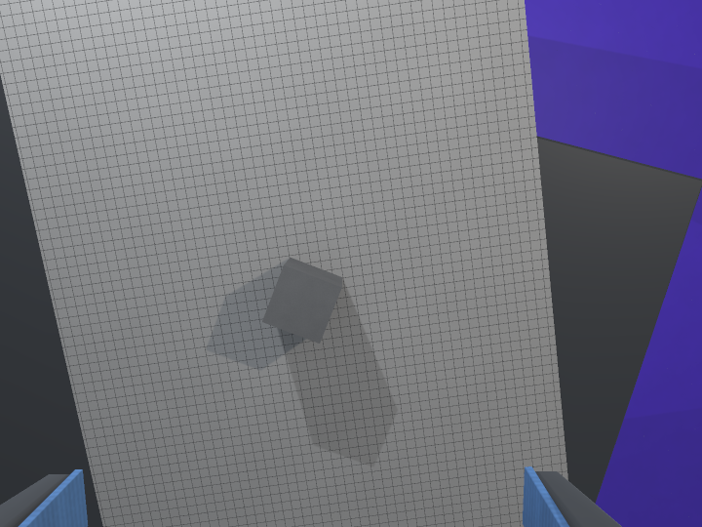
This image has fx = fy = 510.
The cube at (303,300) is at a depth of 386 millimetres.
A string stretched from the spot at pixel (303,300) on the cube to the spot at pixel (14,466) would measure 310 millimetres.
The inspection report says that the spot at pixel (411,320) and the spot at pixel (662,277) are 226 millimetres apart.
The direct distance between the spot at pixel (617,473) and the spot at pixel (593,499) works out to 1035 millimetres.
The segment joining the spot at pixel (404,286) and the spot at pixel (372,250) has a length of 43 millimetres.
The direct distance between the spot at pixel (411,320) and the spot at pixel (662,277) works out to 226 millimetres.
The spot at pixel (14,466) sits 473 millimetres from the camera.
